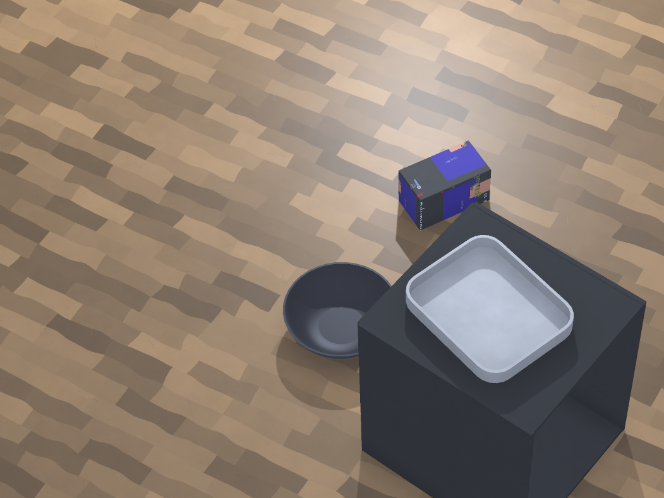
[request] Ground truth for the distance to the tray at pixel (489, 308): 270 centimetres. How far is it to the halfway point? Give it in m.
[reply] 1.35 metres
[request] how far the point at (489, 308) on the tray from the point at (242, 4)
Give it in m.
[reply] approx. 1.09 metres
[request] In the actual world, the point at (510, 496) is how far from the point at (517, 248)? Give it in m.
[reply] approx. 0.36 metres
